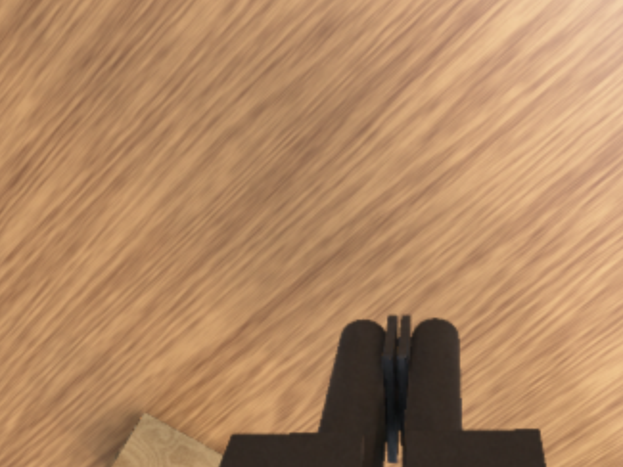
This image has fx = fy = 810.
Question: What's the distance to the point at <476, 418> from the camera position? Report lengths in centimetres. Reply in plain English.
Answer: Its depth is about 26.8 centimeters.

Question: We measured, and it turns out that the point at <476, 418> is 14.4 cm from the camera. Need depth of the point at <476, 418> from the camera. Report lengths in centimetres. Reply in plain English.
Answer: 14.4 centimeters, as you mentioned.

